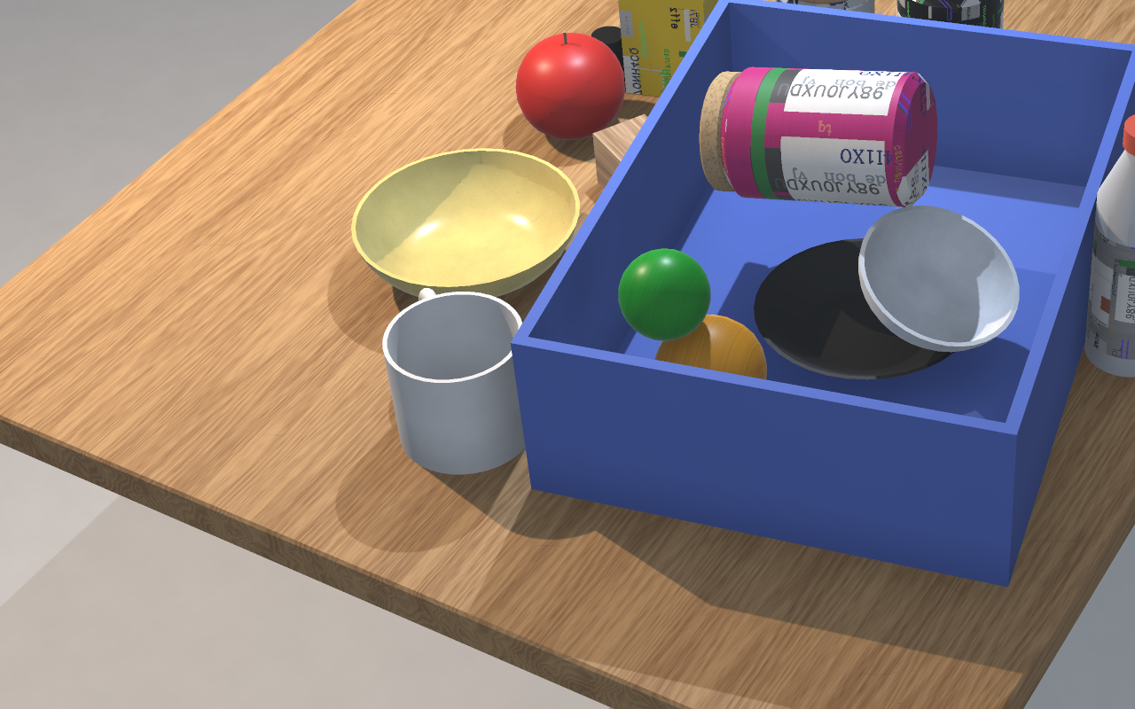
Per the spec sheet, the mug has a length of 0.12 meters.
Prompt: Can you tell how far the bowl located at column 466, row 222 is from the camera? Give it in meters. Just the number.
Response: 1.61

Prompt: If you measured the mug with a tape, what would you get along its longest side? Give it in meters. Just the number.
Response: 0.12

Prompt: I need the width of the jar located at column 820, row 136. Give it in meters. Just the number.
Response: 0.09

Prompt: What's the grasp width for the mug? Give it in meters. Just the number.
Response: 0.08

